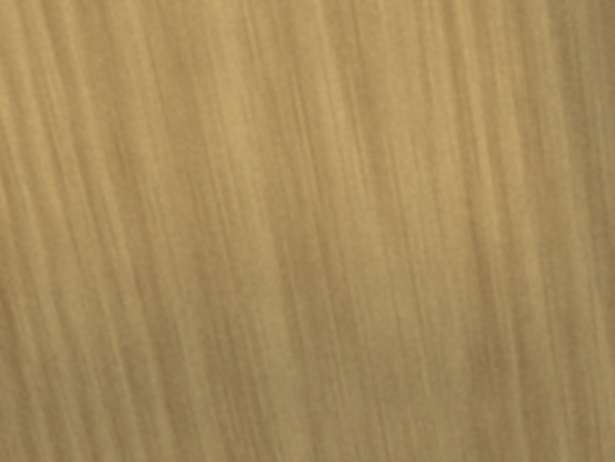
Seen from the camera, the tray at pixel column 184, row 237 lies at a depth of 12.2 cm.
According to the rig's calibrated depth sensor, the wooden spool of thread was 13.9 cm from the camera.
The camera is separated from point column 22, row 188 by 11.8 cm.
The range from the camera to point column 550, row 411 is 13.2 cm.
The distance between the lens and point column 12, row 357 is 12.4 cm.
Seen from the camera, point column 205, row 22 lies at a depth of 11.5 cm.
